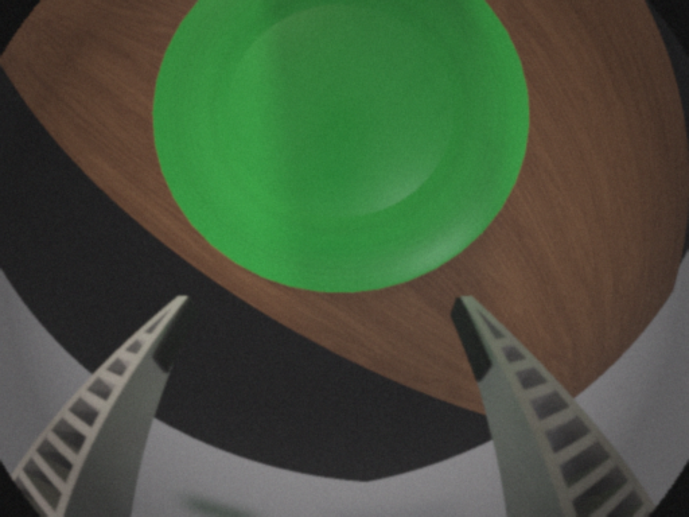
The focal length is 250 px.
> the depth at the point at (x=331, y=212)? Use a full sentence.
The range from the camera to the point at (x=331, y=212) is 0.143 m.
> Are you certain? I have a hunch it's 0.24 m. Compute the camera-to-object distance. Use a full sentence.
The depth of the point at (x=331, y=212) is 0.143 m.
